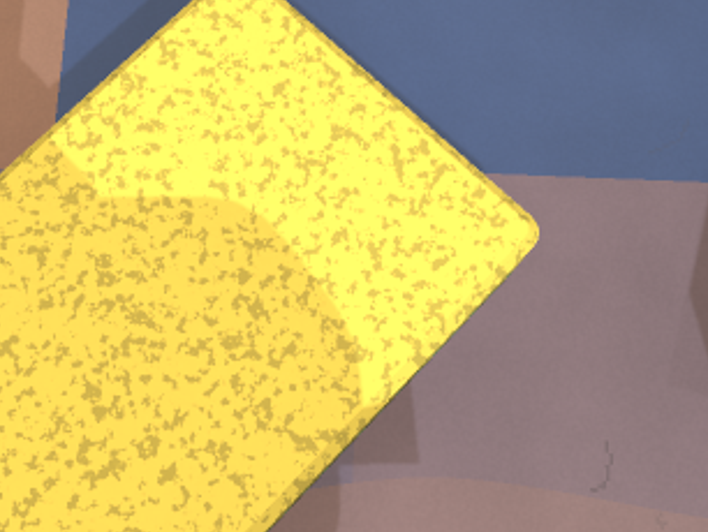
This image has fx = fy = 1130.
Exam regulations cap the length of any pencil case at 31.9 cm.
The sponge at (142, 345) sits 17.7 cm from the camera.
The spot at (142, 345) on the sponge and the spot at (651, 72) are 11.2 cm apart.
